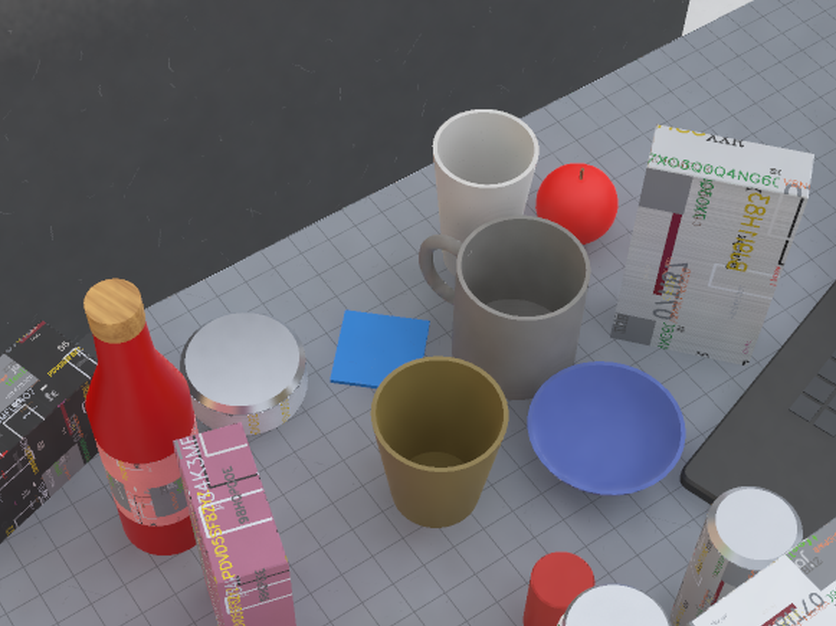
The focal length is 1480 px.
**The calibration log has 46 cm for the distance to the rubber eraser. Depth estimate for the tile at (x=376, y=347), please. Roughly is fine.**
104 cm.

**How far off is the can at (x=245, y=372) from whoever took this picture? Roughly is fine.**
99 cm.

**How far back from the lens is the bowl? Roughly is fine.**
100 cm.

